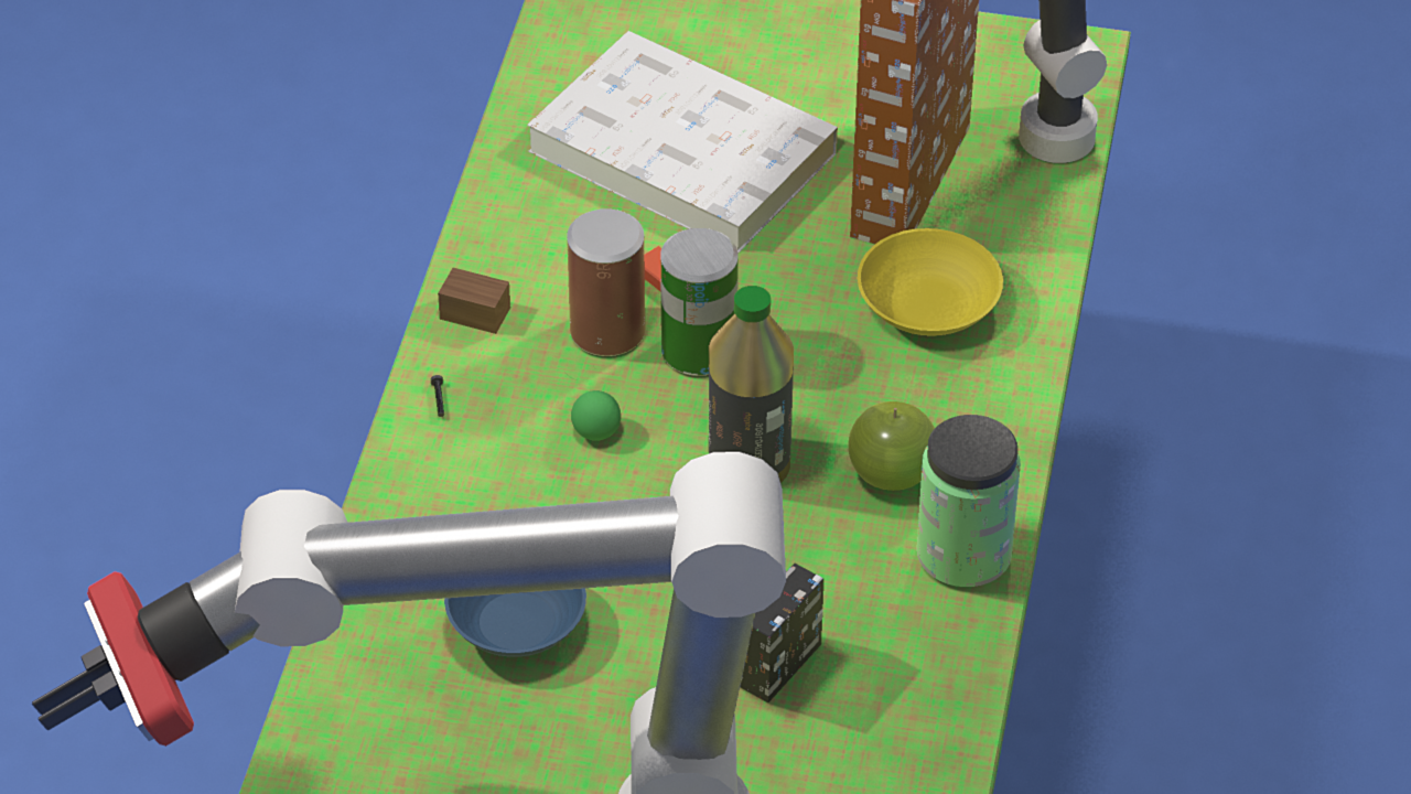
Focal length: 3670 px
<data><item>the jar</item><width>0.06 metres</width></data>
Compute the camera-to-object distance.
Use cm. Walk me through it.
Actual size ≈ 6.0 cm, as given
Opposite edges: (920, 496), (1016, 504)
Apparent size = √((1016 − 920)² + (504 − 496)²) = 96 px
Distance = focal length × actual size ÷ apparent size = 3670 × 6.0 ÷ 96 = 229.4 cm
